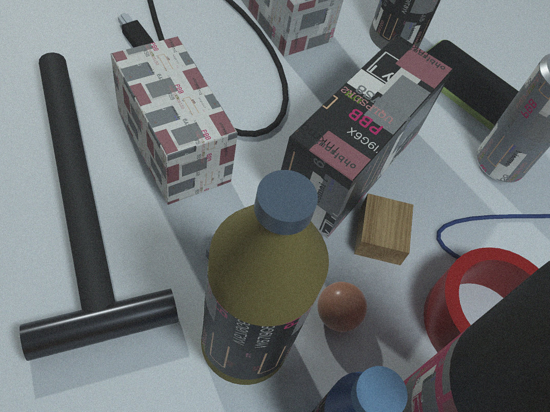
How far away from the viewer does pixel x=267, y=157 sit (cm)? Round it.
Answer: 56
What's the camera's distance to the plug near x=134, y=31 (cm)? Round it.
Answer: 61
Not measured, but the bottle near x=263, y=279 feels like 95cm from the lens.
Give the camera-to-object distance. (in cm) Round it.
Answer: 31
